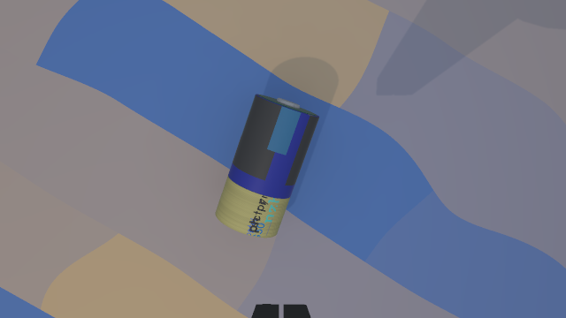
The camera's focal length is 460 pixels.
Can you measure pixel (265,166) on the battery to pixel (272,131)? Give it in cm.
They're about 1.3 cm apart.
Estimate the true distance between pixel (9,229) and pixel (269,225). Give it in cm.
That's roughly 11.4 cm.
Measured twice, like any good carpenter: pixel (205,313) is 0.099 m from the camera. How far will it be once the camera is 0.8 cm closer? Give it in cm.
That comes to 9.1 cm.
